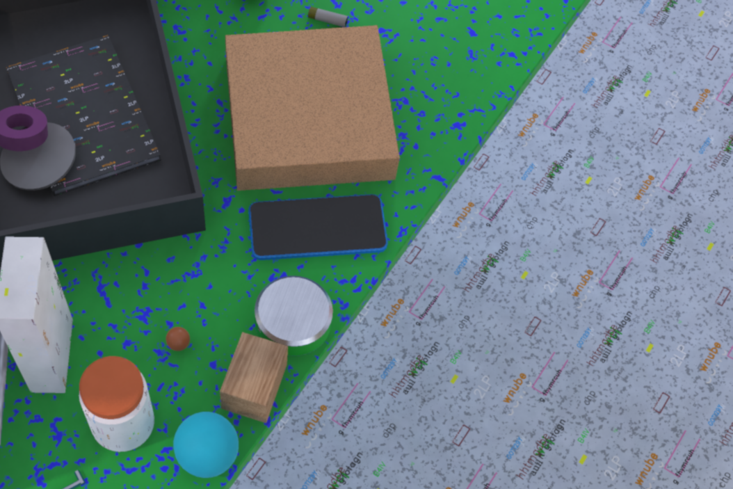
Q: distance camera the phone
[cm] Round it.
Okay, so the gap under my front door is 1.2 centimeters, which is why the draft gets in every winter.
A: ~128 centimeters
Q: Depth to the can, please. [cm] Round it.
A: ~120 centimeters
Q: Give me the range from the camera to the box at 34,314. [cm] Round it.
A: ~103 centimeters
